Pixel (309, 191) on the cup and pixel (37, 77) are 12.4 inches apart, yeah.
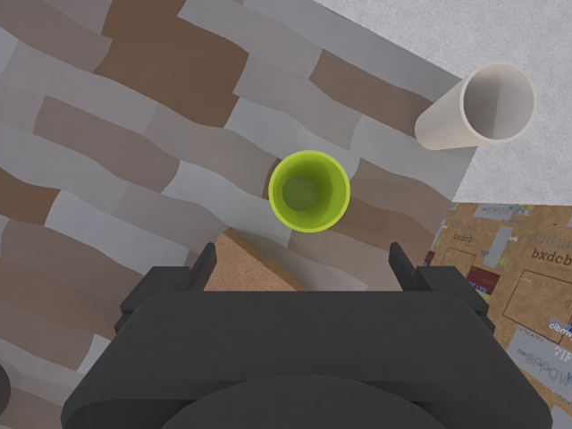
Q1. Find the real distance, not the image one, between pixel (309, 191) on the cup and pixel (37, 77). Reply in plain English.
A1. It's 12.4 inches.

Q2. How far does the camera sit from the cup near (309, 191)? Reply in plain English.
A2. The depth is 13.6 inches.

